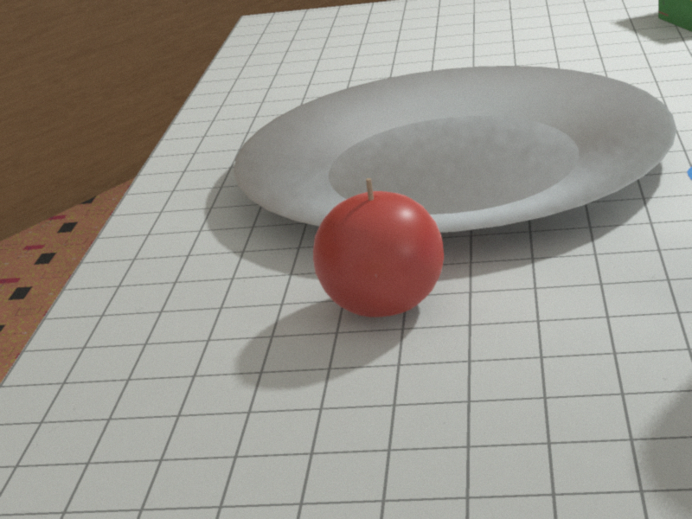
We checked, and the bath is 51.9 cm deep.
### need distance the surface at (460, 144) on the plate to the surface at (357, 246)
~22.4 cm

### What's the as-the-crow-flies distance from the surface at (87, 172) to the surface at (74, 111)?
~15.8 cm

